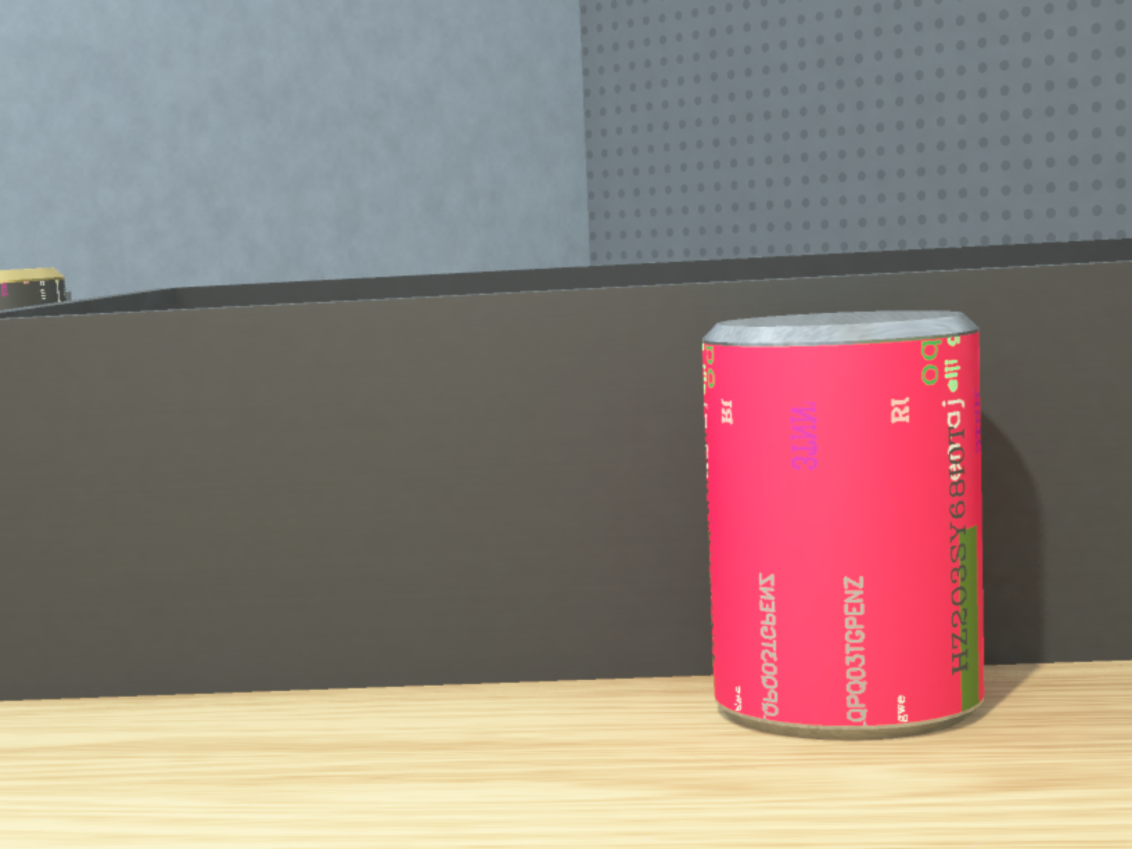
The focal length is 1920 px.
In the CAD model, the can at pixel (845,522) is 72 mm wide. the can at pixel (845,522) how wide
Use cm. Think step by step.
Physical span = 7.2 cm (given)
No estimate is needed, so the answer is 7.2 cm.
